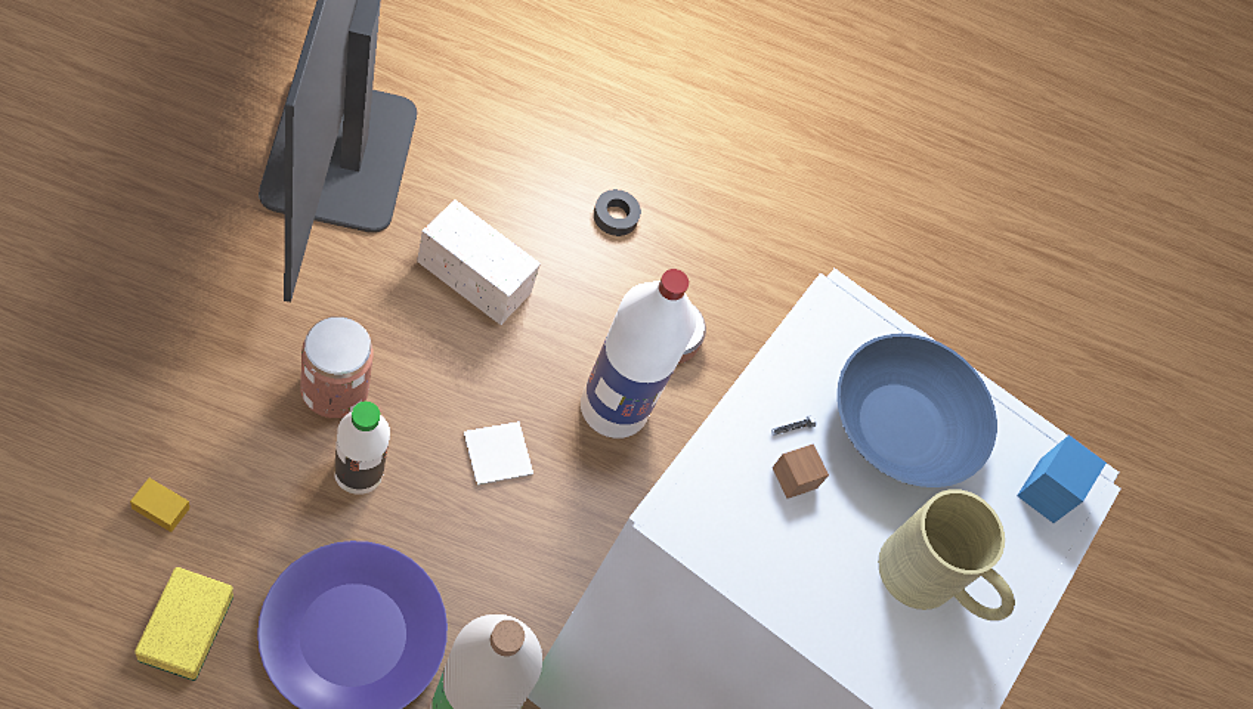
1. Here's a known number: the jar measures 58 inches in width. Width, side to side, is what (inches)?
About 3 inches, going by the photo. Is 58 inches a typo?
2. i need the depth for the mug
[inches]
The depth is 44 inches.
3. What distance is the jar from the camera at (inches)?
Somewhere near 62 inches.
